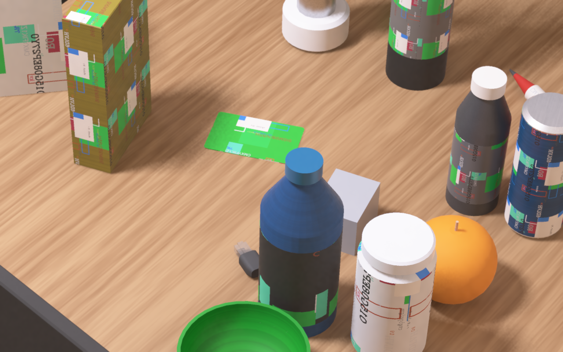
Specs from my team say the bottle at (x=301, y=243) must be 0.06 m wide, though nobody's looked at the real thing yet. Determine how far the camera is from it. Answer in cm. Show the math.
Physical size ≈ 6.7 cm
Edges: (259, 239), (341, 244)
Apparent size = sqrt((341 - 259)^2 + (244 - 239)^2) = 82 px
Focal length ≈ 1620 px
Depth = focal length * physical size / apparent size = 1620 * 6.7 / 82 = 132.4 cm
